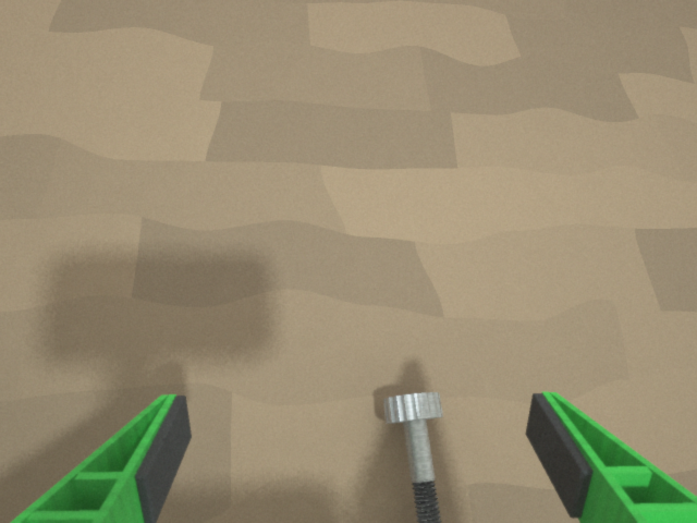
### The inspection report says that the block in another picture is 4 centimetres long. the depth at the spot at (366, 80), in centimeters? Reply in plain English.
22 centimetres, roughly.

